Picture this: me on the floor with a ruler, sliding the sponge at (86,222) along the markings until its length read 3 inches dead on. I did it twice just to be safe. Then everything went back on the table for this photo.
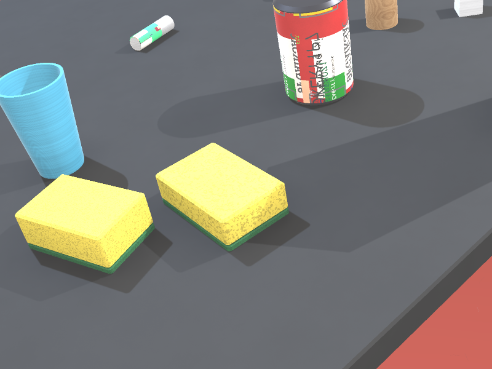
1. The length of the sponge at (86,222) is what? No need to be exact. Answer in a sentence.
The true length of the sponge at (86,222), not its pixel size, is 3 inches.
